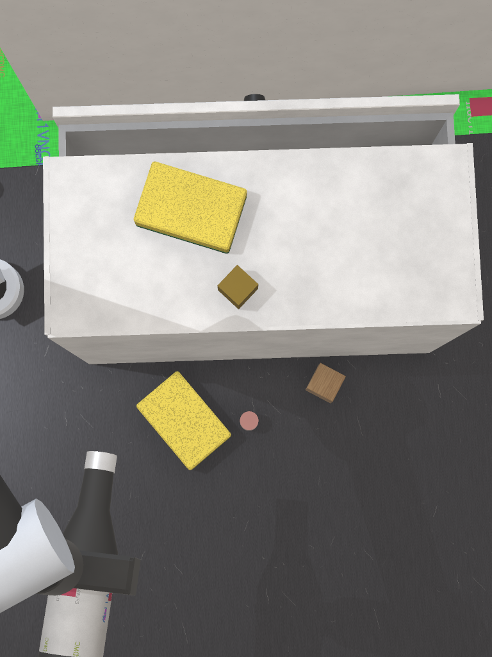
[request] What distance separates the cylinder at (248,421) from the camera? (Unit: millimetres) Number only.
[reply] 1360
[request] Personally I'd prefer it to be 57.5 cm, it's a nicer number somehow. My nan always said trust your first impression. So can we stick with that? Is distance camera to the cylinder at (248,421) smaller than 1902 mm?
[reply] yep
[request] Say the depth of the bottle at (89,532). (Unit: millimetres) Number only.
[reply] 988
